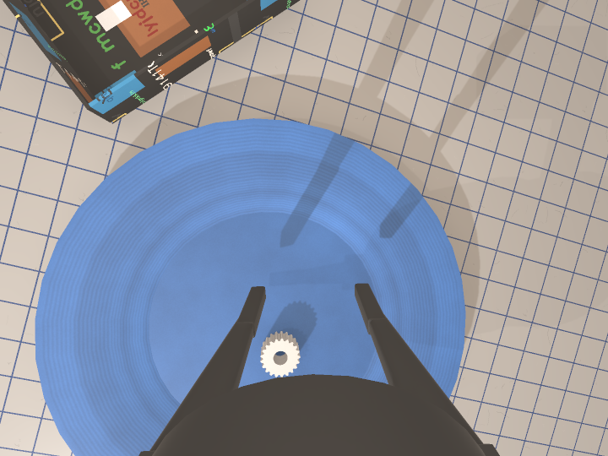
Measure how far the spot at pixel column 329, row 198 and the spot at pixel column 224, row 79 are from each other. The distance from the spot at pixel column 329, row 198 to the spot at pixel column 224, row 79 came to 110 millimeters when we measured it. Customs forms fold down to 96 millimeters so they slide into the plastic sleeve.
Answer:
110 millimeters
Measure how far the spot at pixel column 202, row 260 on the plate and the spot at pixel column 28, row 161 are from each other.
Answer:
128 millimeters
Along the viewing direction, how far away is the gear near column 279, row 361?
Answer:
190 millimeters
